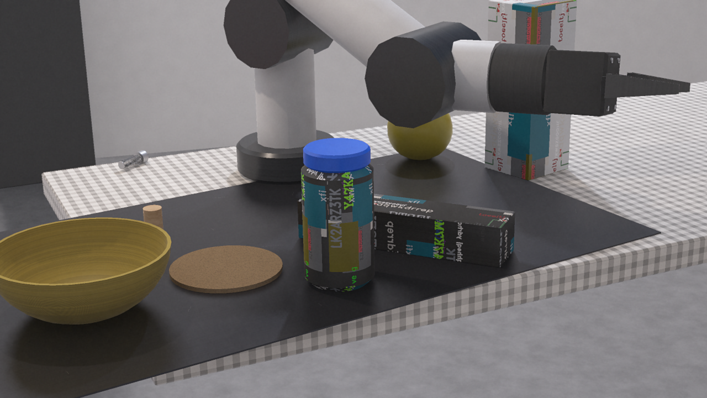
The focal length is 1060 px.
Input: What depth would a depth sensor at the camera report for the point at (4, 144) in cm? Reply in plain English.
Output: It's about 393.2 centimetres away.
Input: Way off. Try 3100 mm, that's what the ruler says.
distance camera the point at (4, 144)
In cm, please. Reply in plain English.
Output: That's 310 centimetres.
